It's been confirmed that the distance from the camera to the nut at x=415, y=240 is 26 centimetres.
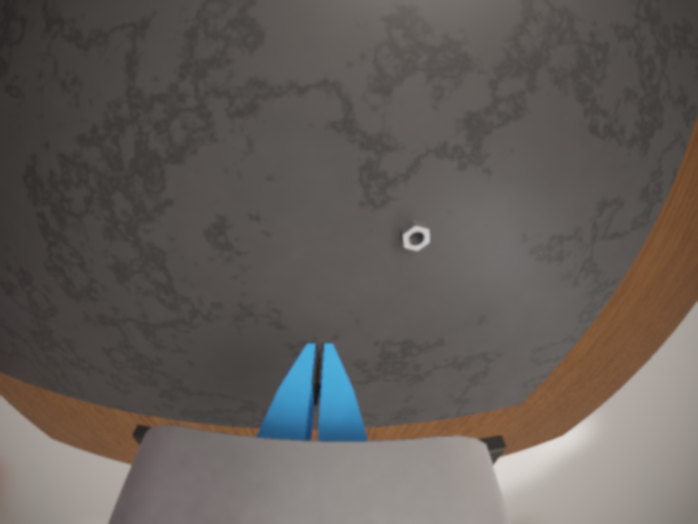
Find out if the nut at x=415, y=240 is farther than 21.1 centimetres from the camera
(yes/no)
Yes.
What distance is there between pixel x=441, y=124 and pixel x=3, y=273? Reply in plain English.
It comes to 54.2 centimetres.
